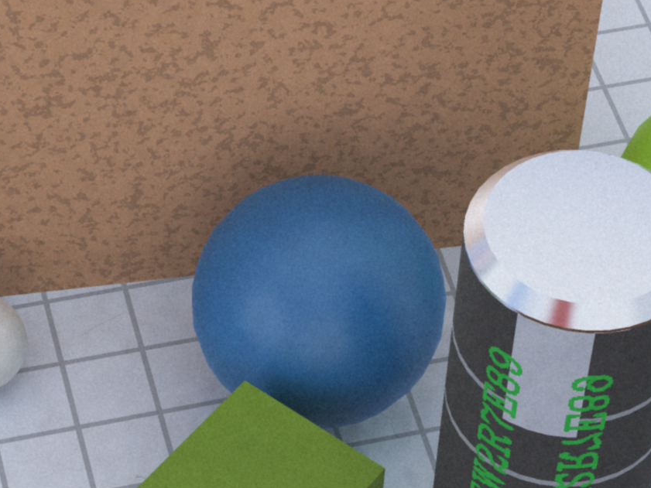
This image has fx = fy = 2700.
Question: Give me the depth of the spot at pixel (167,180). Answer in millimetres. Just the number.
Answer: 723

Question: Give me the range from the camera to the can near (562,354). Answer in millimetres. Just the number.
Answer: 586

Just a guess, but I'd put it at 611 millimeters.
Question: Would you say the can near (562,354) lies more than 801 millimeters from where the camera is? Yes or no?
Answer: no

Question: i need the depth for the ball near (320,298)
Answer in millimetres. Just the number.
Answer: 674

